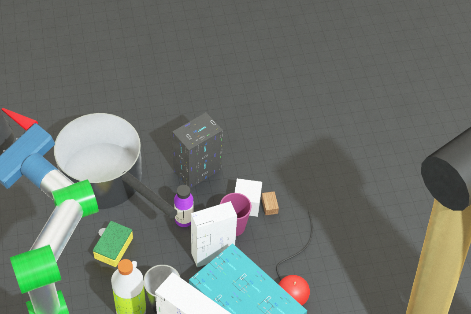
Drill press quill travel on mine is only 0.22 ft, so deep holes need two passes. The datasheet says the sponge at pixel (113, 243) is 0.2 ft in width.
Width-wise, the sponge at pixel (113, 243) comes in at 0.2 ft.
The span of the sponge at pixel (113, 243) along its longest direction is 0.3 ft.
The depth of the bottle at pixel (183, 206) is 6.3 ft.
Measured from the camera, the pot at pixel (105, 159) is 6.8 ft away.
